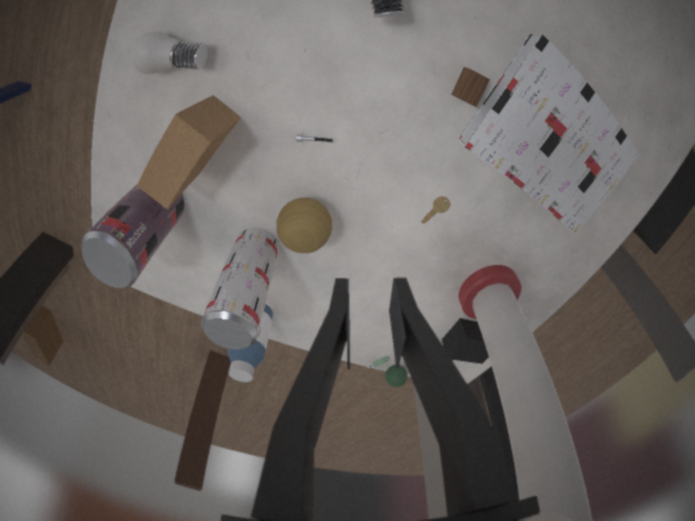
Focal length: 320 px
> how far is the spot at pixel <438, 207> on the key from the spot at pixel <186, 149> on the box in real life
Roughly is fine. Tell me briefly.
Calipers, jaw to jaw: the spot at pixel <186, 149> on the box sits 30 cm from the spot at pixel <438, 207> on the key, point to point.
The answer is 30 cm.
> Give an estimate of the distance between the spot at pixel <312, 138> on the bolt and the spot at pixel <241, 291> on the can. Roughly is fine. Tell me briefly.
Straight line: 18 cm.
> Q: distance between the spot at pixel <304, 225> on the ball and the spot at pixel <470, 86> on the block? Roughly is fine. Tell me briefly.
Straight line: 24 cm.
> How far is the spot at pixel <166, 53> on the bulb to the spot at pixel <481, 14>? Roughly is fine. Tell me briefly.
33 cm
